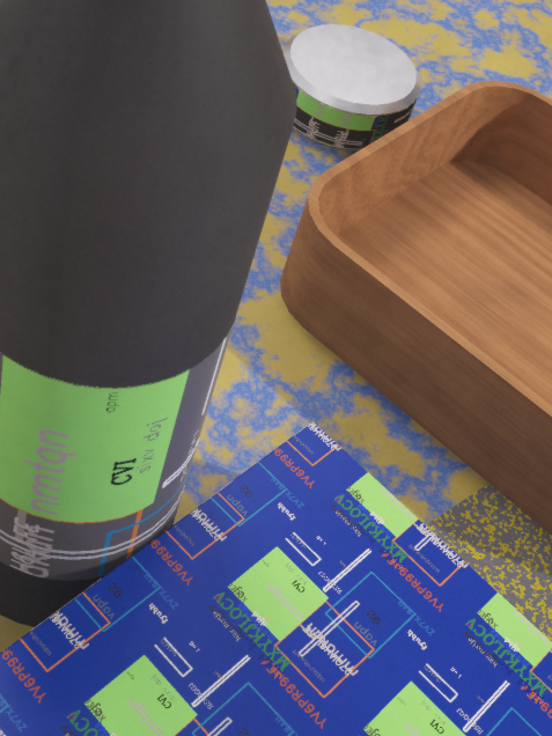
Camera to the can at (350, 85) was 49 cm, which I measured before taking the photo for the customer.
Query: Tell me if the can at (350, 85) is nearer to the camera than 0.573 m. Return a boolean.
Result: true
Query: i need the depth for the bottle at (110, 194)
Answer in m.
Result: 0.2 m
